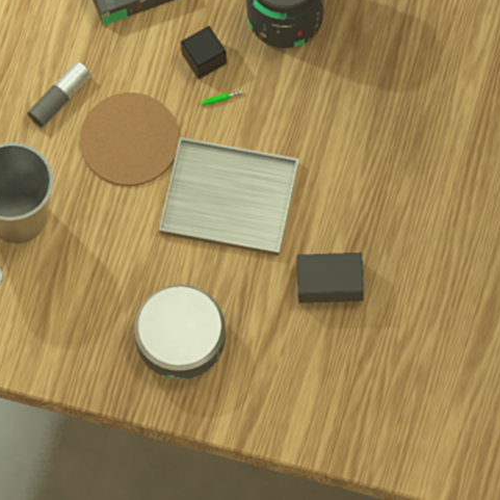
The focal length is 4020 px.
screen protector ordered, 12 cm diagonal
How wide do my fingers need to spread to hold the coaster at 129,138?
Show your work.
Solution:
Distance from the camera ≈ 386.5 cm
Endpoints: (80, 139), (178, 139)
Size in the image = 178 - 80 = 98 px
Actual size = distance from the camera · size in the image / focal length = 386.5 · 98 / 4020 = 9.4 cm
